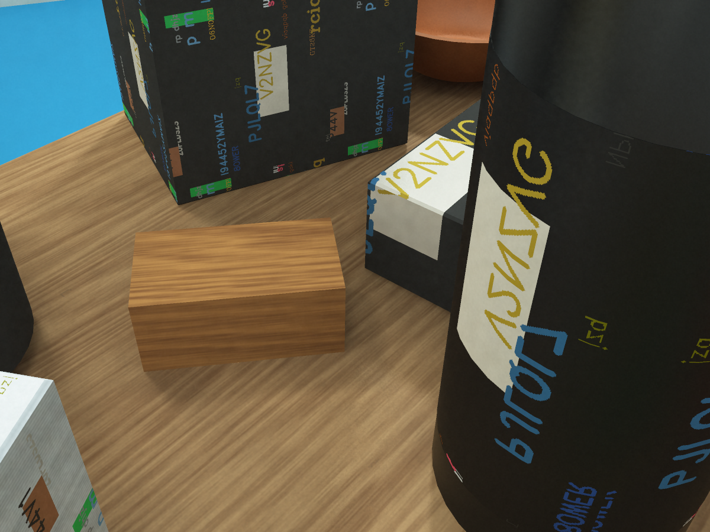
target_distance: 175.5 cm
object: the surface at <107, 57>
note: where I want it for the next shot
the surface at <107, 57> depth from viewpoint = 217.3 cm
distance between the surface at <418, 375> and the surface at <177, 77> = 12 cm
